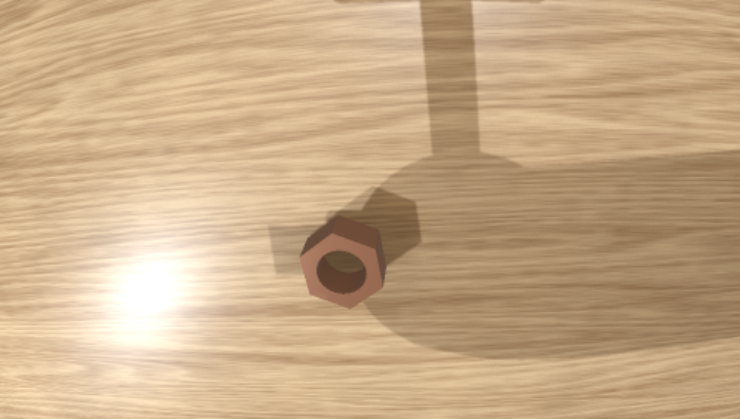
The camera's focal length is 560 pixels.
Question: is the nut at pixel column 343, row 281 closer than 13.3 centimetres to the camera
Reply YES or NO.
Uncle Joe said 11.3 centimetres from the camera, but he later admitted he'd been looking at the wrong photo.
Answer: NO

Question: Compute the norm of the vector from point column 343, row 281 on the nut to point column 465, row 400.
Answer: approx. 7.8 centimetres

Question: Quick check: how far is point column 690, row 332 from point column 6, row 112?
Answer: approx. 28.5 centimetres

